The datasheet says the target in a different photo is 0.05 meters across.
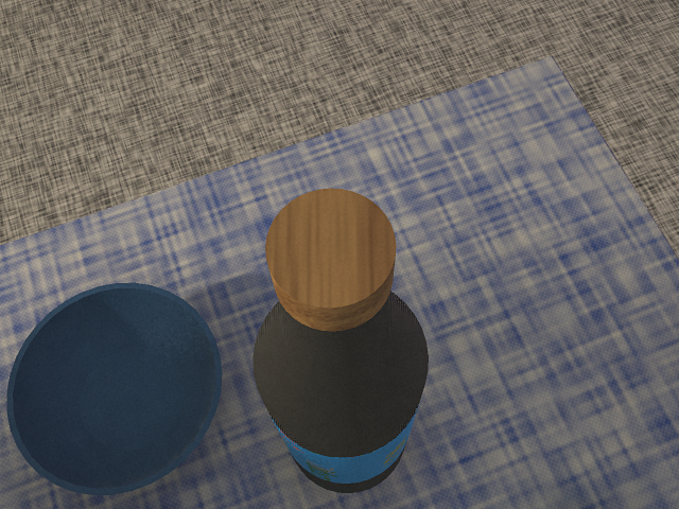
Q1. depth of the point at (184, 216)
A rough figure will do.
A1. That's 0.44 meters.

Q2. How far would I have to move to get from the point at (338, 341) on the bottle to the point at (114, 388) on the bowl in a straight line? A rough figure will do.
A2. Roughly 0.24 meters in a straight line.

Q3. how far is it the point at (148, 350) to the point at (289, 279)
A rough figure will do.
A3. About 0.25 meters, straight-line.

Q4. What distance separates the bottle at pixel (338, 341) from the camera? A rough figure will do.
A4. 0.19 meters, roughly.

